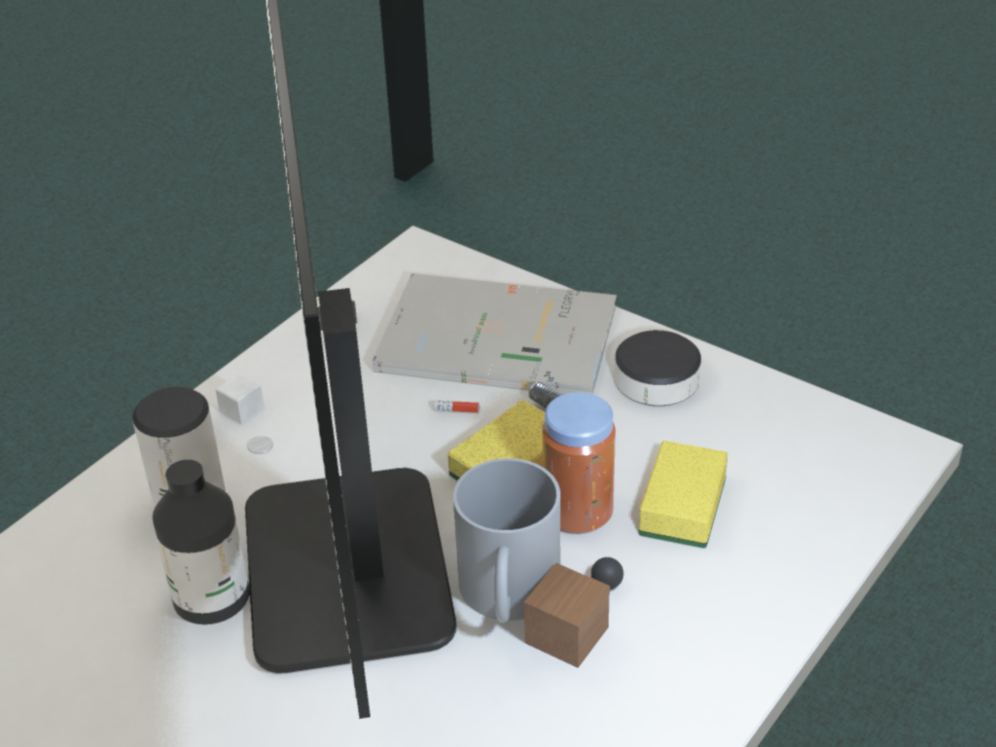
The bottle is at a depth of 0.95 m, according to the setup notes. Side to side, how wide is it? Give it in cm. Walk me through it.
Depth = 95.0 cm (as stated)
Endpoints: (159, 549), (238, 533)
Apparent span = √((238 − 159)² + (549 − 533)²) = 81 px
Focal length ≈ 1510 px
True span = depth × apparent span / focal length = 95.0 × 81 / 1510 = 5.1 cm
